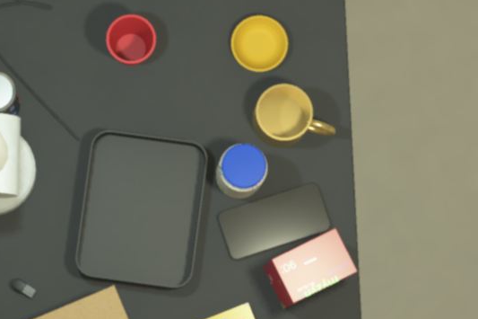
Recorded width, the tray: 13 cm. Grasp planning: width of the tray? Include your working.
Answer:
Physical span ≈ 13.0 cm (from the question)
Answer: 13.0 cm
